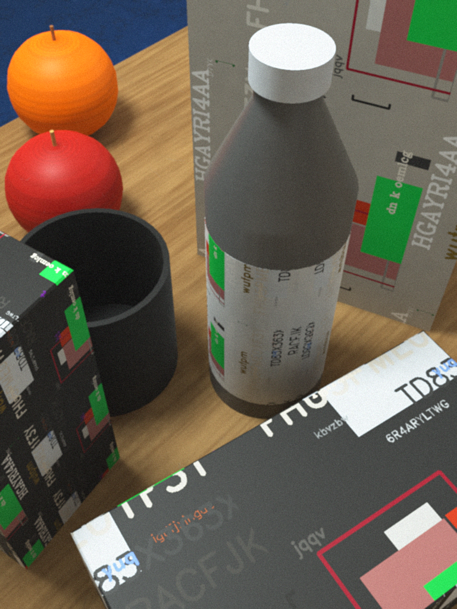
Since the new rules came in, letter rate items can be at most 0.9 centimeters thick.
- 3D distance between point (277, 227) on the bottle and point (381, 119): 9.5 centimeters
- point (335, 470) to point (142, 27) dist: 179 centimeters
